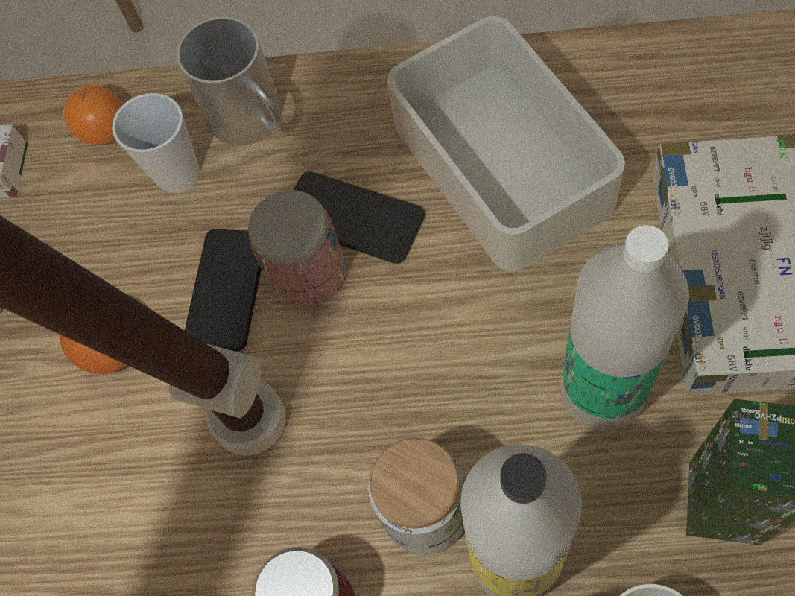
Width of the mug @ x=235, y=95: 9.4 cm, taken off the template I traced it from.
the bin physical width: 18.9 cm
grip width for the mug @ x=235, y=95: 9.4 cm
